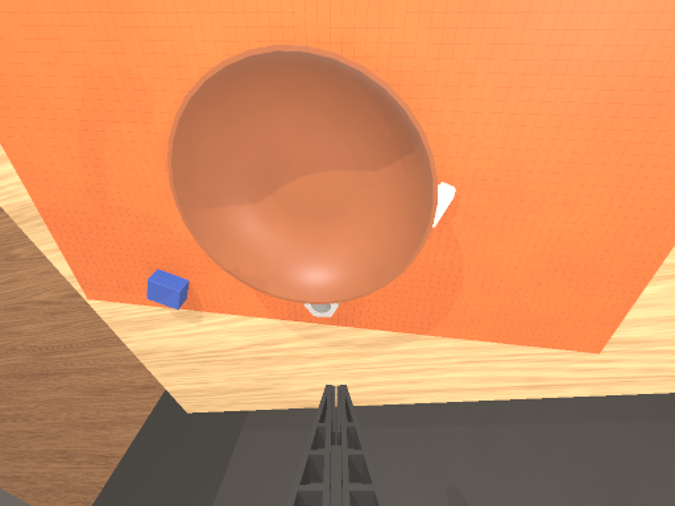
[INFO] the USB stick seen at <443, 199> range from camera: 26.6 centimeters
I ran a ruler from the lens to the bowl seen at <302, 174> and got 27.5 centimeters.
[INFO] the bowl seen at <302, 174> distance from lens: 27.5 centimeters
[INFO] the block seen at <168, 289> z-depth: 35.2 centimeters
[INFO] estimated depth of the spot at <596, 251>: 28.2 centimeters
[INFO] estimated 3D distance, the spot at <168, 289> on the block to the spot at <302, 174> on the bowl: 20.1 centimeters
